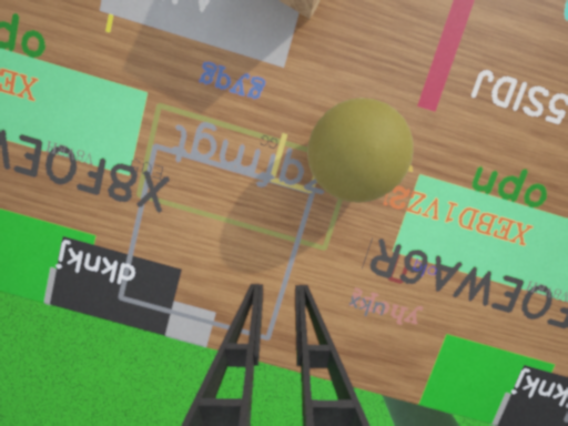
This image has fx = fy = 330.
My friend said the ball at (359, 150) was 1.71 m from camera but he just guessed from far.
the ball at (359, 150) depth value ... 0.12 m
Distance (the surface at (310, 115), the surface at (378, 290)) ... 0.09 m
